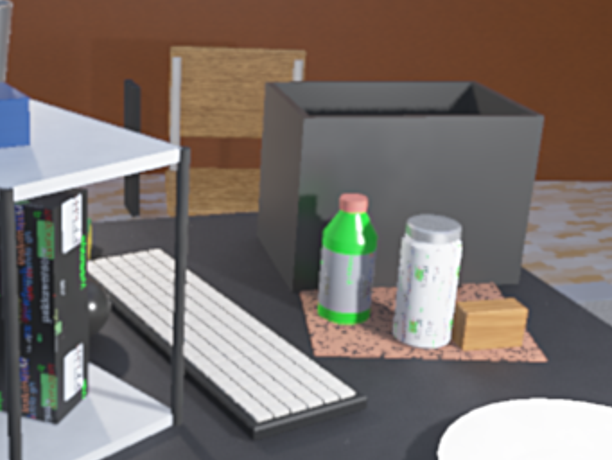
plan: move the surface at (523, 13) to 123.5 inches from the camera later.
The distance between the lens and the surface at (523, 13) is 184 inches.
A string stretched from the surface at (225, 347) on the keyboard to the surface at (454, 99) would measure 21.9 inches.
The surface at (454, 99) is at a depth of 56.1 inches.
